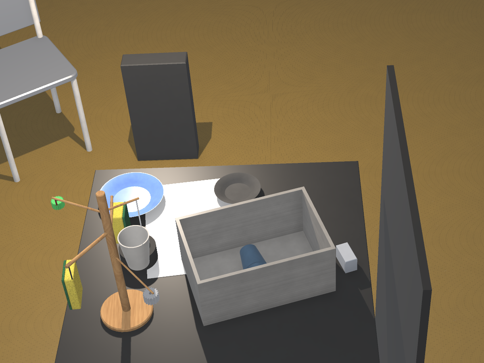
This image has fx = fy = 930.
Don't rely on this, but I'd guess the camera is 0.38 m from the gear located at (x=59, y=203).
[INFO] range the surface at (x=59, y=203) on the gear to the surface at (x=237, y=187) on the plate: 0.72 m.
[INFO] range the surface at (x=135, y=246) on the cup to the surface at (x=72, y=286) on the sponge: 0.18 m.
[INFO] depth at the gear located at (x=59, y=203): 2.35 m.
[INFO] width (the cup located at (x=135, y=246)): 0.07 m.
